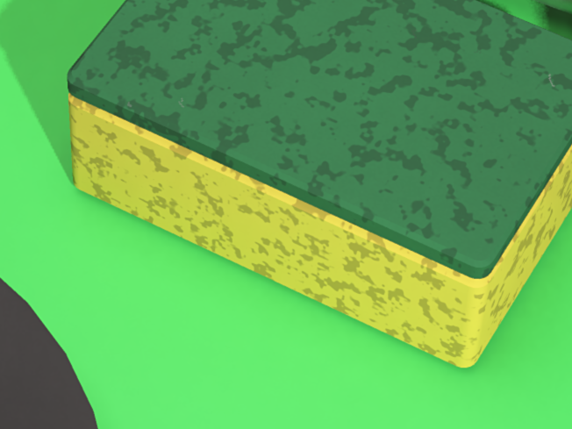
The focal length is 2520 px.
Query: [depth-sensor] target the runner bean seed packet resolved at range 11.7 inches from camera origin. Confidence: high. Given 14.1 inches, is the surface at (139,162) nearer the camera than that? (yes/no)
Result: no
